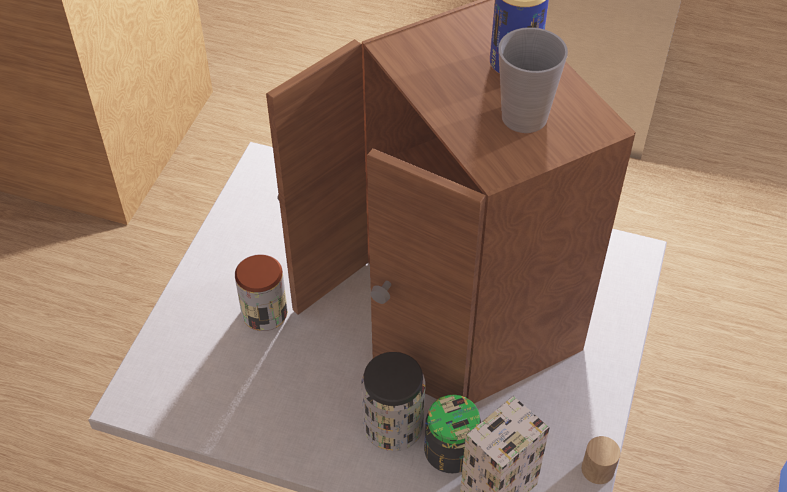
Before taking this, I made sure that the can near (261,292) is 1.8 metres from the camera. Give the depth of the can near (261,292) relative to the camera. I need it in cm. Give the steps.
Distance from the camera = 180.0 cm (as stated)
No estimate is needed, so the answer is 180.0 cm.
